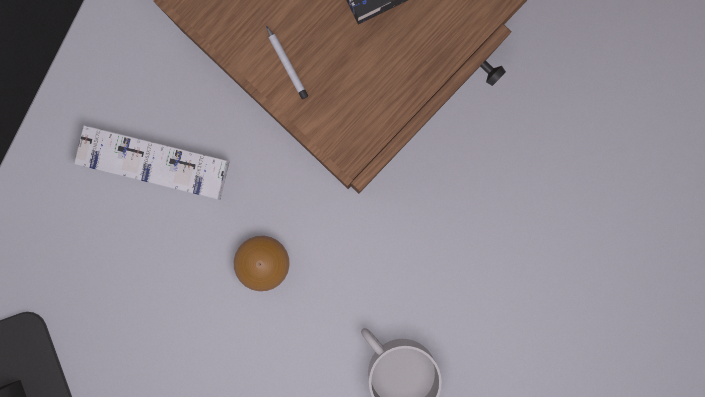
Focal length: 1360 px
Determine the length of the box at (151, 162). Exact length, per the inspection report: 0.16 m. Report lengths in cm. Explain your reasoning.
Real size = 16.0 cm (from the question)
No estimate is needed, so the answer is 16.0 cm.
